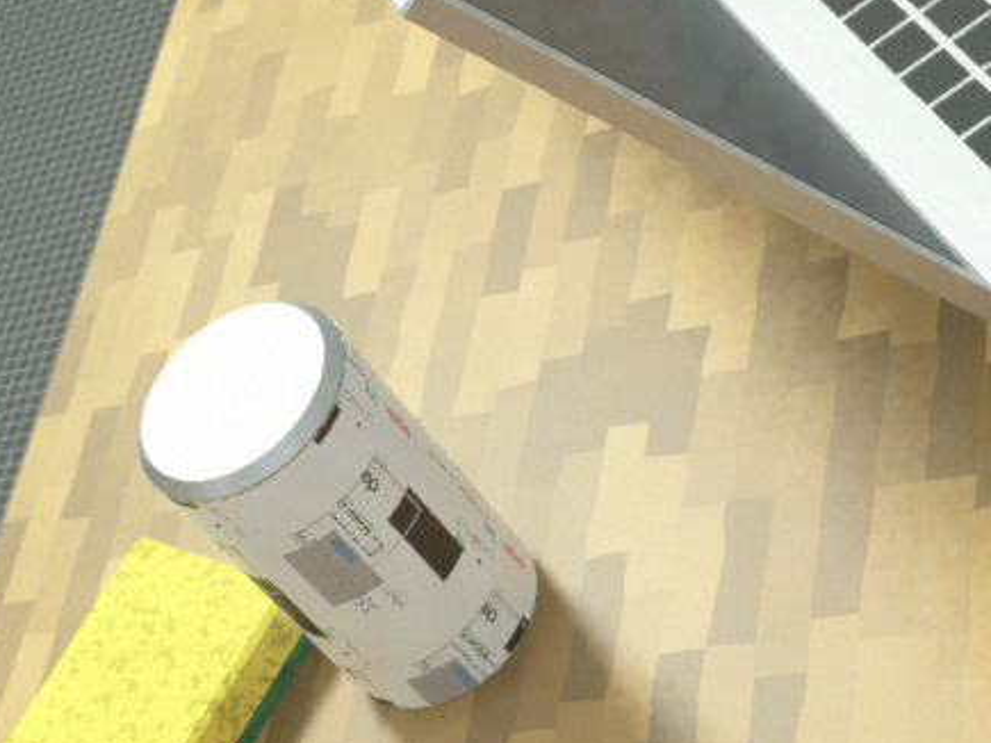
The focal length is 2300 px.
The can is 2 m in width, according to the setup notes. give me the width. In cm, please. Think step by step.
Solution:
2 m can't be right, so I'll go by the picture.
Depth ≈ 63.9 cm
Endpoints: (259, 590), (422, 427)
Apparent span = √((422 − 259)² + (590 − 427)²) = 231 px
Actual span = depth × apparent span / focal length = 63.9 × 231 / 2300 = 6.4 cm
